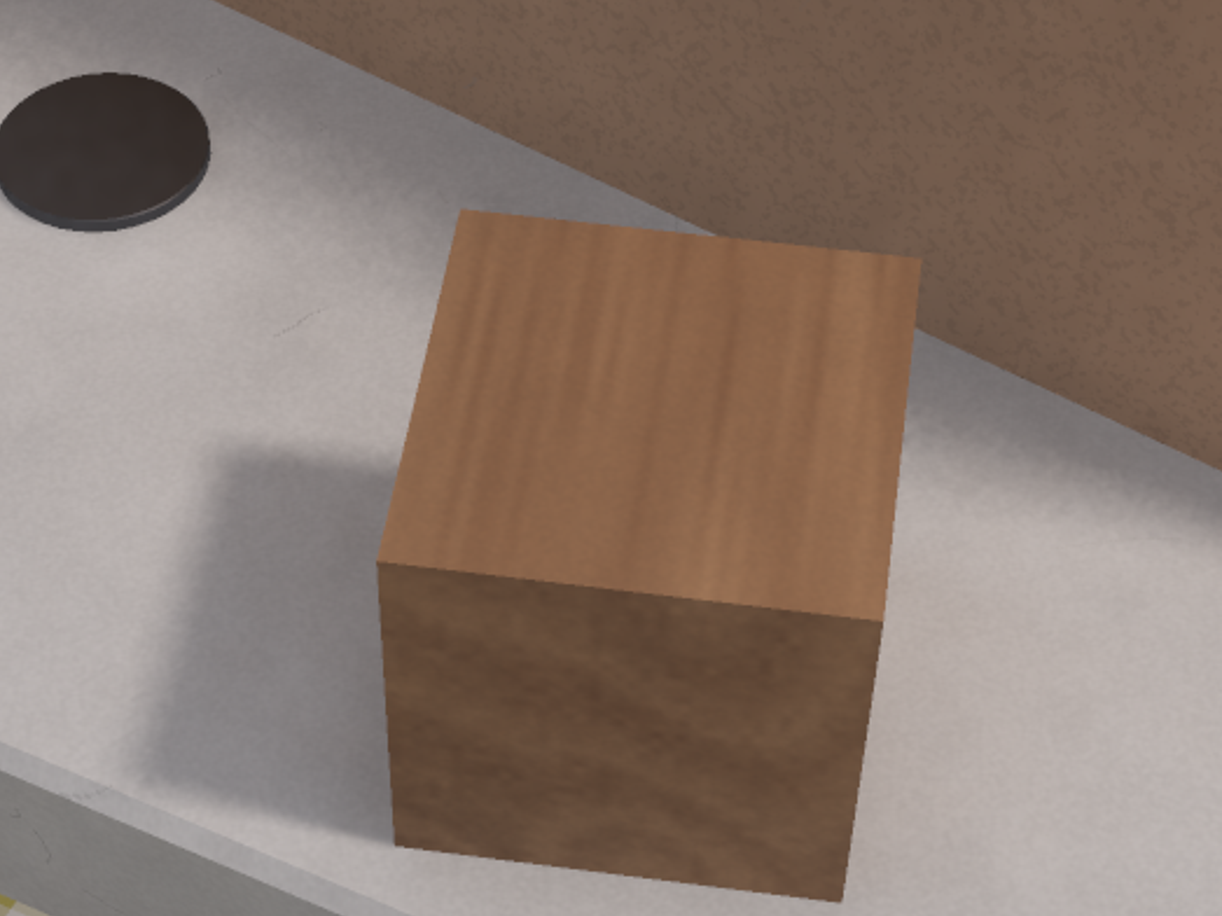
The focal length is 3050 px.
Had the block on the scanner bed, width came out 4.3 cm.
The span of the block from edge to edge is 4.3 cm.
